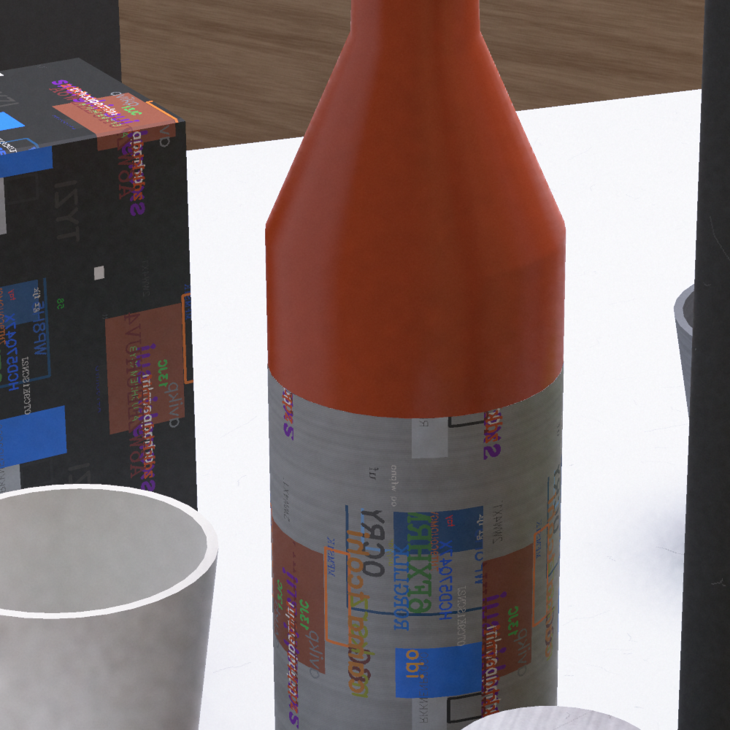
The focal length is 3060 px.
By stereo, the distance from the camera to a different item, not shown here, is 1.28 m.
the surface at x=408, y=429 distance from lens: 0.75 m
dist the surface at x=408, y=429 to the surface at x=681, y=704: 0.1 m
